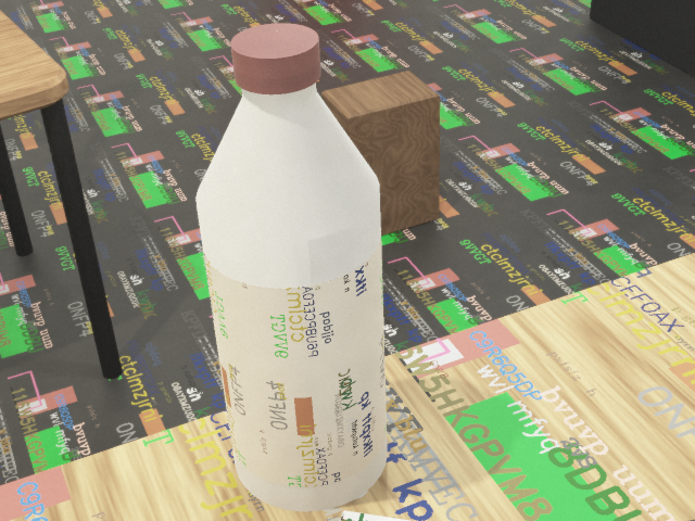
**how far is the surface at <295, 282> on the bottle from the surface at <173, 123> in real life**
1.802 meters

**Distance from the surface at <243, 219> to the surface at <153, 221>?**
1.483 meters

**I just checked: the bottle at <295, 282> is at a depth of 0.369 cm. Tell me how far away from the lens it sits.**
Roughly 0.369 meters. The 0.369 cm figure must have the wrong number or unit.

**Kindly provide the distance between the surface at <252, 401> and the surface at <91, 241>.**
0.991 meters

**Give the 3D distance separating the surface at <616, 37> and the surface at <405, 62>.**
0.493 meters

